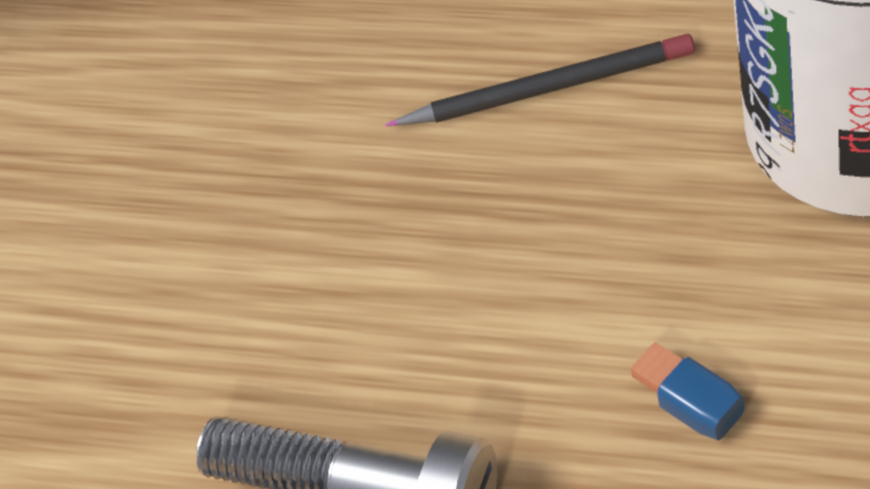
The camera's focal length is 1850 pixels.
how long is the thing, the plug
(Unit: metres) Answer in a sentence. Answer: The overall length of the plug works out to 0.037 m.
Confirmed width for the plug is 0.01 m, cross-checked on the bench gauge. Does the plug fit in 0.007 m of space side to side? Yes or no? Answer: No.
